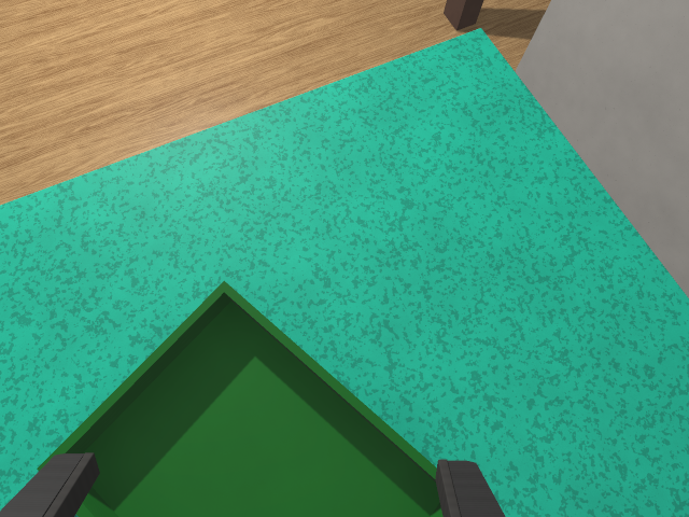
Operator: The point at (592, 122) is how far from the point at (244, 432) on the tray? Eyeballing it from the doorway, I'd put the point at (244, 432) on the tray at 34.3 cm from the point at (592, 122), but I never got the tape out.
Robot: about 53.7 cm
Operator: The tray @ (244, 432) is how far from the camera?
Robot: about 35.2 cm
